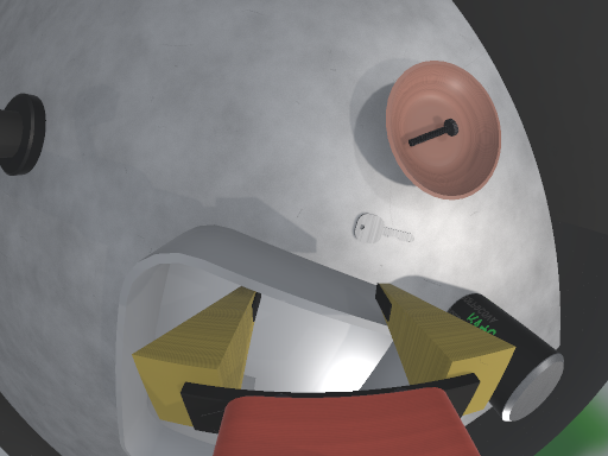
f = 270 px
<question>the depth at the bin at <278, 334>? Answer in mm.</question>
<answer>223 mm</answer>
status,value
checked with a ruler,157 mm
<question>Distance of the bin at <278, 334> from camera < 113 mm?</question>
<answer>No</answer>
